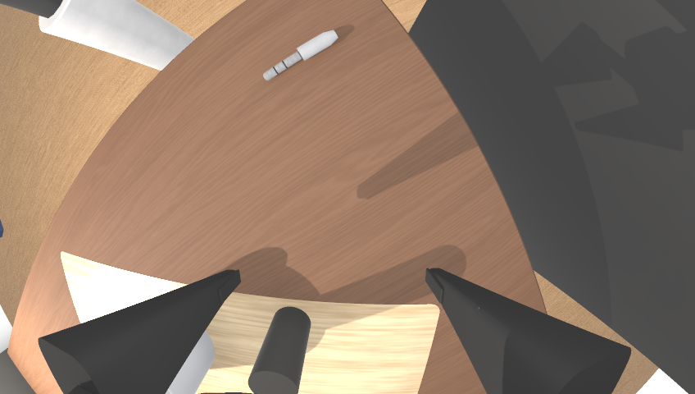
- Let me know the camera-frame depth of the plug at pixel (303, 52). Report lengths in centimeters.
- About 17.3 cm.
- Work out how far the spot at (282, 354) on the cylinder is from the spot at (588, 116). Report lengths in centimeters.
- About 40.8 cm.
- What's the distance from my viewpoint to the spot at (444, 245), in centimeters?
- About 20.8 cm.
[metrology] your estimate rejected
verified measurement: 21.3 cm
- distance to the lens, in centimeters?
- 21.3 cm.
